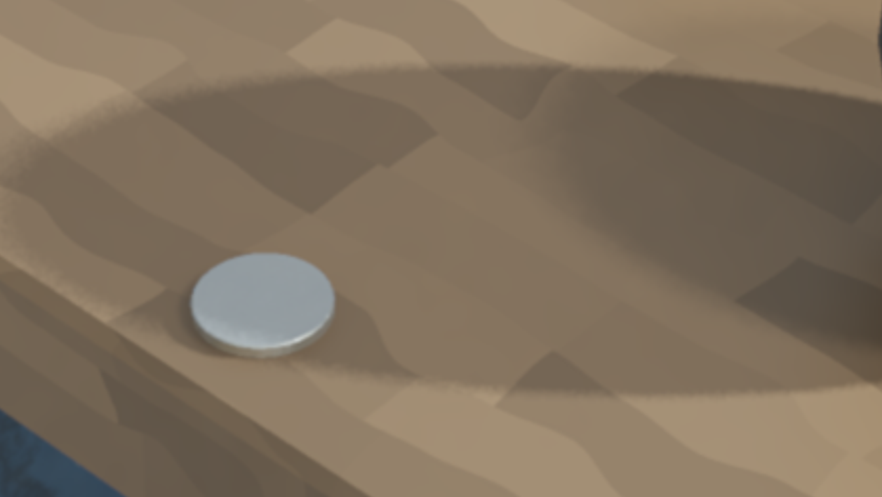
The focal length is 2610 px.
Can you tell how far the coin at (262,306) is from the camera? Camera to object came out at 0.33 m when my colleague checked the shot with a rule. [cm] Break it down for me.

Depth: about 33.0 cm (as stated)
Answer: 33.0 cm
